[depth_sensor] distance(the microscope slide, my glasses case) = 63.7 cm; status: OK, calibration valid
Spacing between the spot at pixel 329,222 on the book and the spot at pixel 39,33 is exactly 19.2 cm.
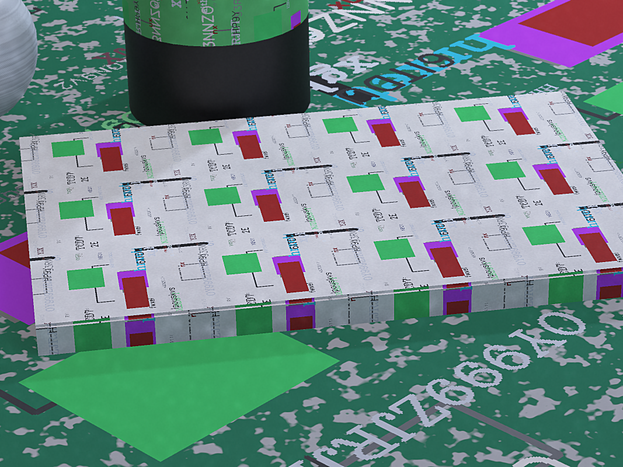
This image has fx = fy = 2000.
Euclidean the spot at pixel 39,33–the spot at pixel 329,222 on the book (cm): 19.2
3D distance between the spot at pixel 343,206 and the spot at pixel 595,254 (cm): 7.2
